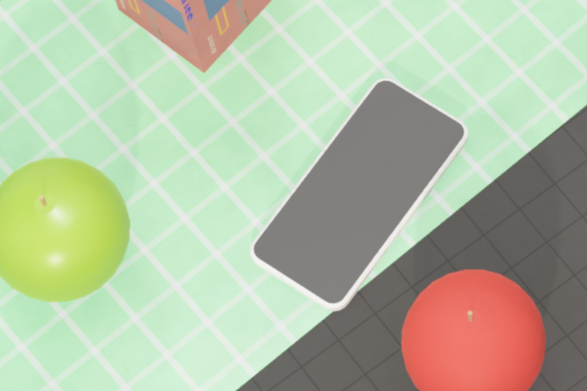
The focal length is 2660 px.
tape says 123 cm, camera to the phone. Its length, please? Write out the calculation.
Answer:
Distance from the camera = 123.0 cm (given)
Endpoints: (290, 286), (427, 101)
Size in pixels = √((427 - 290)² + (286 - 101)²) = 230 px
Actual size = distance from the camera × size in pixels / focal length = 123.0 × 230 / 2660 = 10.6 cm
